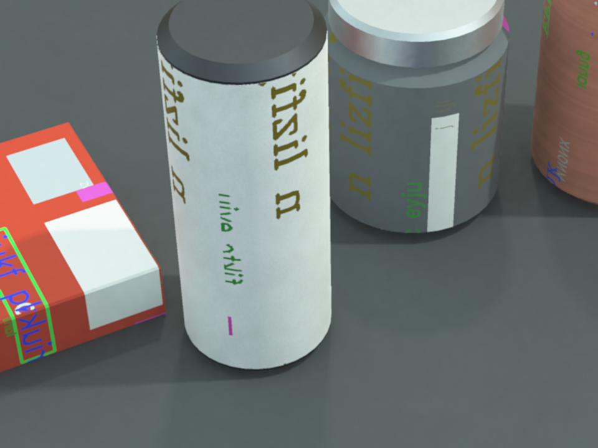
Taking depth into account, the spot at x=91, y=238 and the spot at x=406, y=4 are 14 cm apart.
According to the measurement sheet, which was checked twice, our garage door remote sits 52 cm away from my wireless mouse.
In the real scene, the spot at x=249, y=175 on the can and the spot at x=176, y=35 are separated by 5 cm, point to point.
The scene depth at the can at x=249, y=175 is 51 cm.
